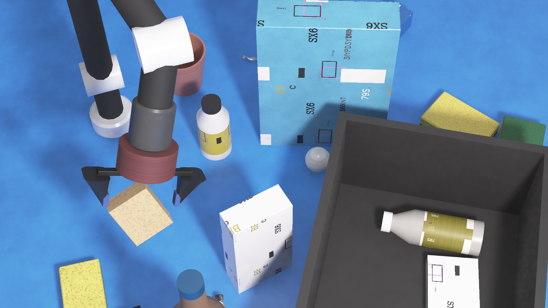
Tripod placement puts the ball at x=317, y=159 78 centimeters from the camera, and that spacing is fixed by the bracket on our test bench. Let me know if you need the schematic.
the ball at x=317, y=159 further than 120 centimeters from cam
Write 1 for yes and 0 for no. 0
